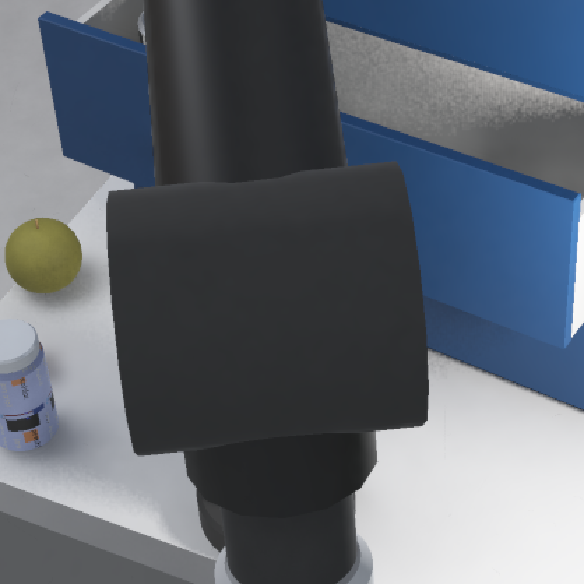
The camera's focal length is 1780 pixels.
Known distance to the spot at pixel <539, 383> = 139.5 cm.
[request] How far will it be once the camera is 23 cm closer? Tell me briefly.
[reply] That comes to 116.5 cm.
